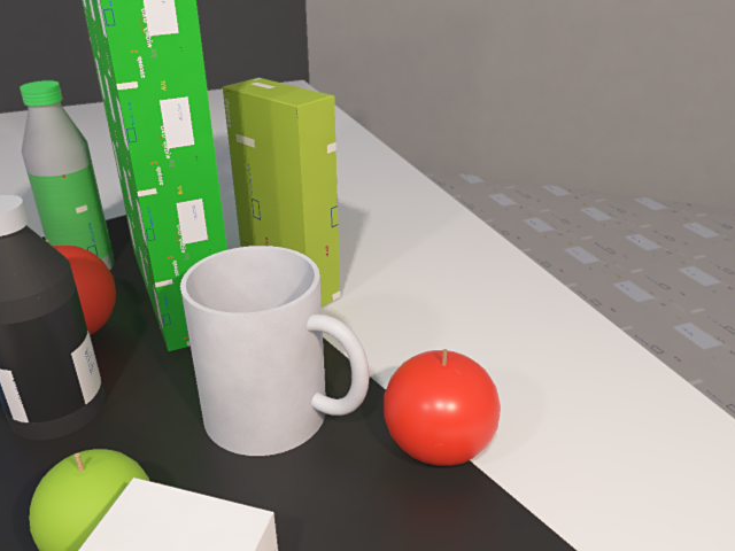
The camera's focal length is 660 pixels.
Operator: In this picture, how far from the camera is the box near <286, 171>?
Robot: 492 mm
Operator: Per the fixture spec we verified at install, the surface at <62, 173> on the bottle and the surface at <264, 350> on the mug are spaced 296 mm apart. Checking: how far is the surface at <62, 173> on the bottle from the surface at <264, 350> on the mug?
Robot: 296 mm
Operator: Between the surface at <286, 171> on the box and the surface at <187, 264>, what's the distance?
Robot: 101 mm
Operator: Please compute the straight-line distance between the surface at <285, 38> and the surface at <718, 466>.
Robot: 1030 mm
